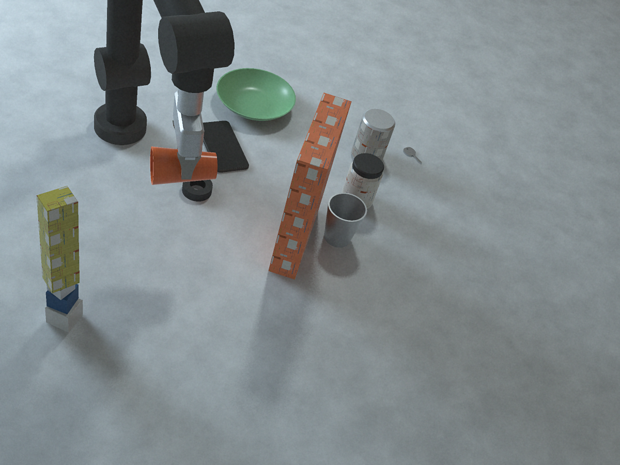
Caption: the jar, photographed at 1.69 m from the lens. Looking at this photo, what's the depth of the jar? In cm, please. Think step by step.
Distance = 169.0 cm (from the question)
So the depth is 169.0 cm.
